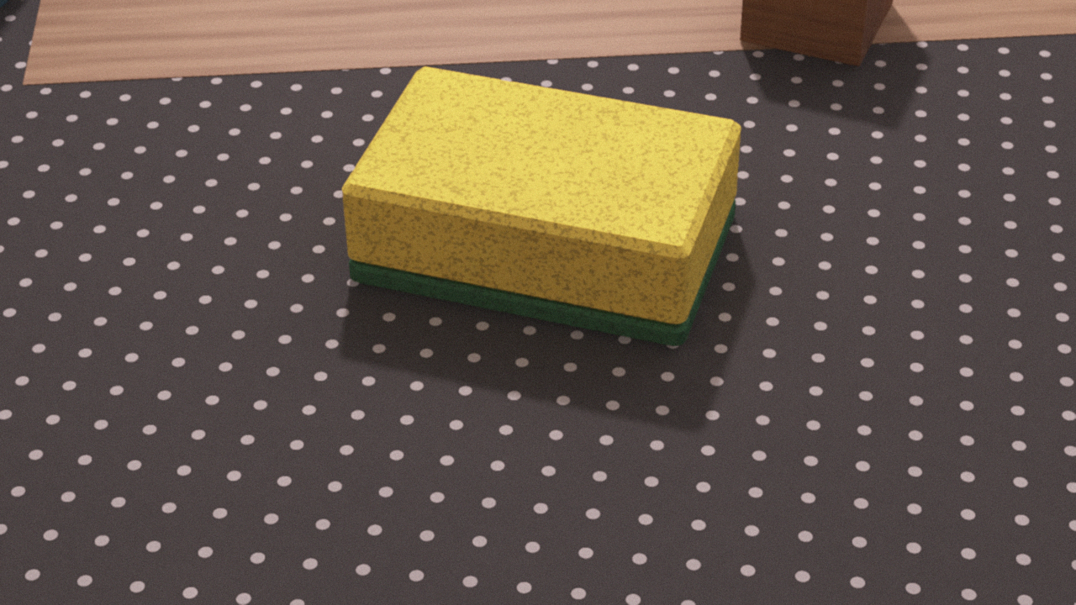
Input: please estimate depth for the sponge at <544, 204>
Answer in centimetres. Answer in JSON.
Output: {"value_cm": 46.8}
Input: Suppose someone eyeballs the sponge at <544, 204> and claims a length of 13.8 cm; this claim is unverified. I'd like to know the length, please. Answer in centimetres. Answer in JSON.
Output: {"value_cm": 9.2}
